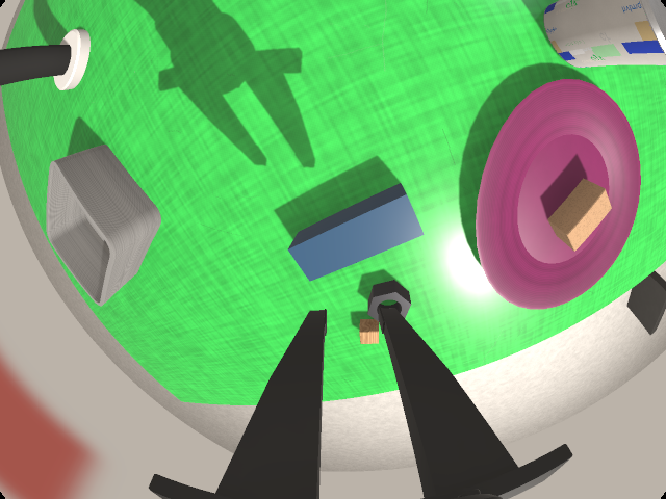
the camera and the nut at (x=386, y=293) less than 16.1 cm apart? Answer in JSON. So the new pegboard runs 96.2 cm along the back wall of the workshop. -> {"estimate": false}
